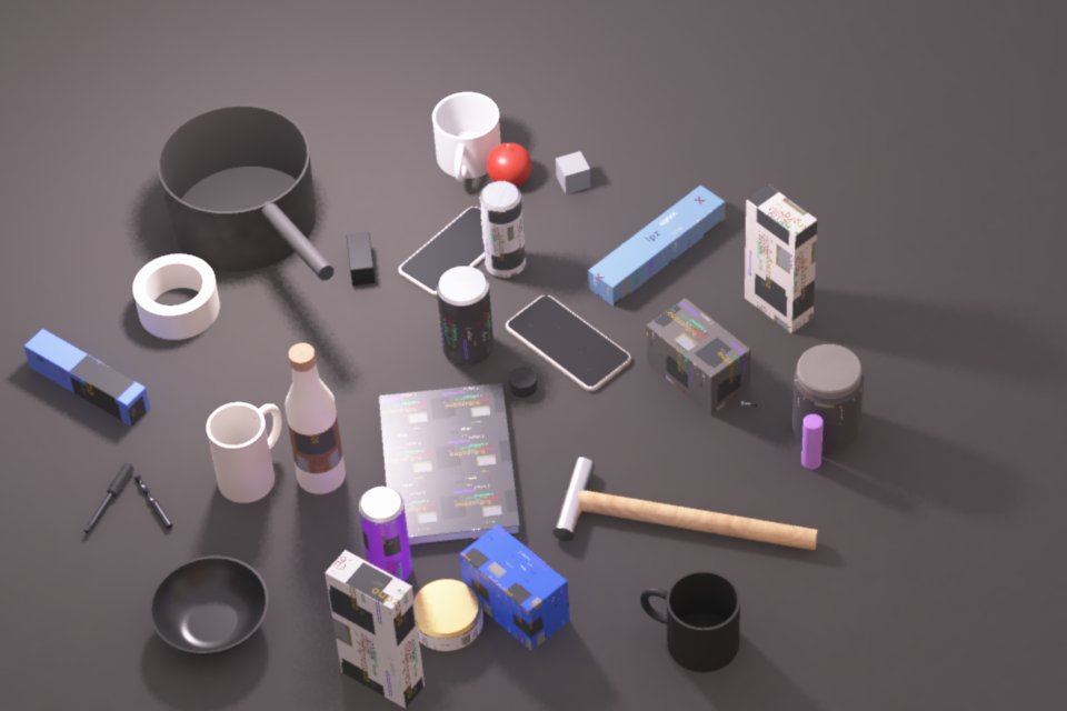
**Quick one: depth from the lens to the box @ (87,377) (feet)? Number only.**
11.8

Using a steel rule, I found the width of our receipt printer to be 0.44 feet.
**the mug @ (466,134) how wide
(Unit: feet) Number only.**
0.3

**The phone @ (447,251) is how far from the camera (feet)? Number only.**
12.3

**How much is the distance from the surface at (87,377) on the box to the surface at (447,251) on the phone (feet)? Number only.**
1.7

